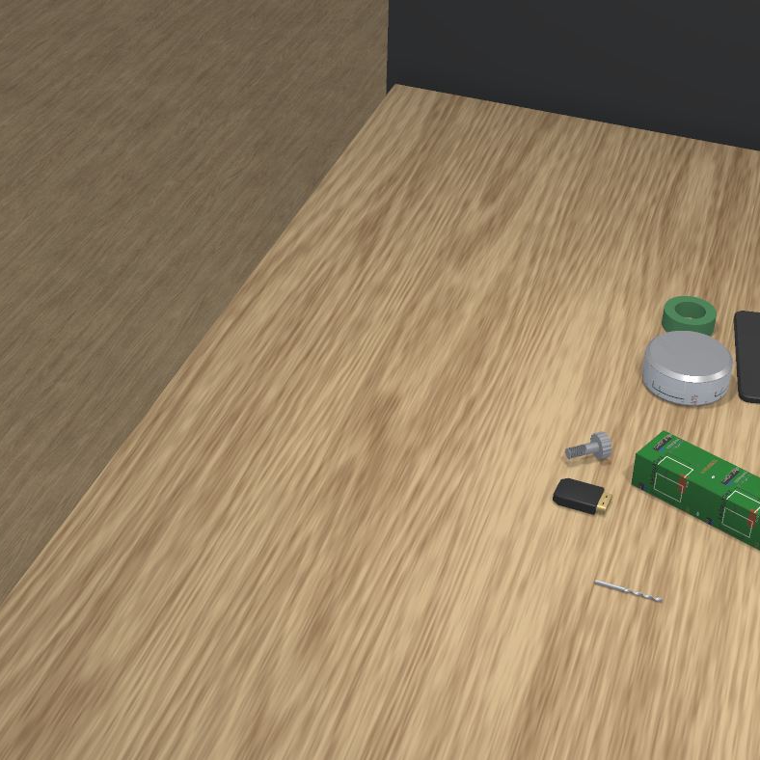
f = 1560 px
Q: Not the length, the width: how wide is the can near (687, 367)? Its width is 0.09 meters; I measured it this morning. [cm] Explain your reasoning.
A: True size: about 9.0 cm (as stated)
No estimate is needed, so the answer is 9.0 cm.
